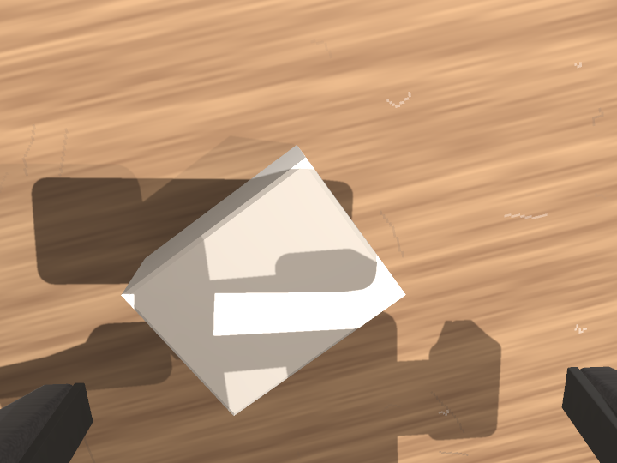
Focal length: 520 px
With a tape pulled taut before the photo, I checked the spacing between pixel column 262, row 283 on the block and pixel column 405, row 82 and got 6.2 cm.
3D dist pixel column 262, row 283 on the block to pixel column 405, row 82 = 6.2 cm
